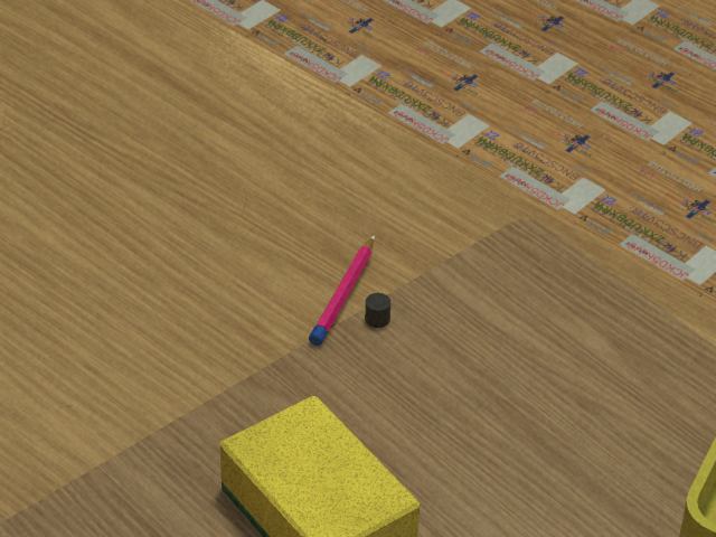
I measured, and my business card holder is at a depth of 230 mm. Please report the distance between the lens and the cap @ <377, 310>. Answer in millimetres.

1197

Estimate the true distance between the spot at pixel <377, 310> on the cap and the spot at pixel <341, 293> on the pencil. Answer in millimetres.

31

